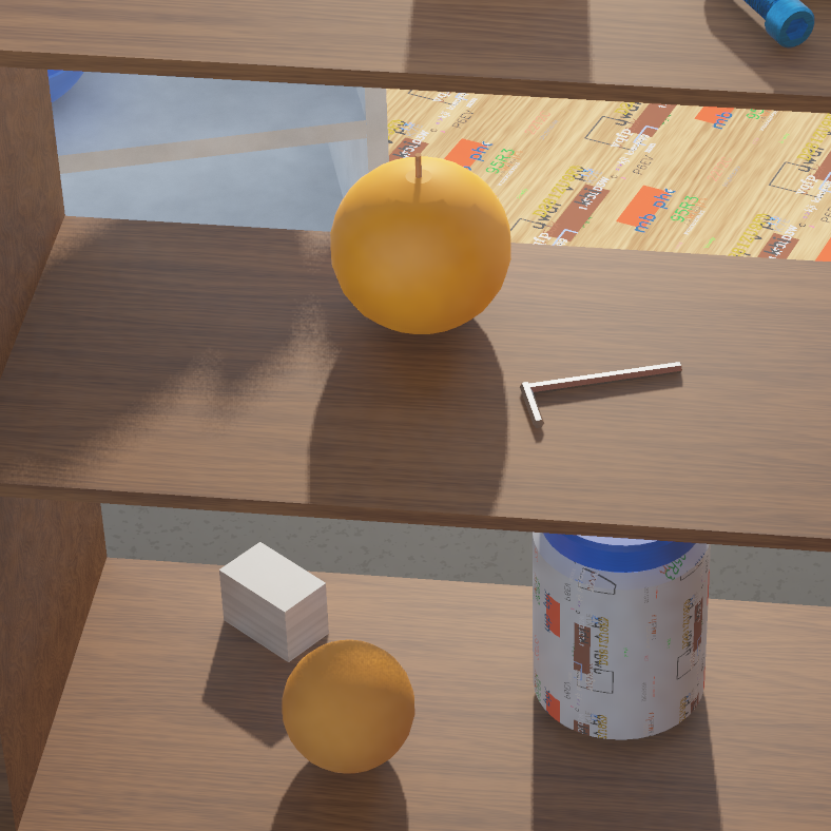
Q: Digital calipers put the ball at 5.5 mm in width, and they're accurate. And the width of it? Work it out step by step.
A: 5.5 mm can't be right, so I'll go by the picture.
Depth ≈ 127.4 cm
Opposite edges: (282, 707), (413, 707)
Size in the image = 413 − 282 = 131 px
Focal length ≈ 3020 px
Physical size = depth × size in the image / focal length = 127.4 × 131 / 3020 = 5.5 cm
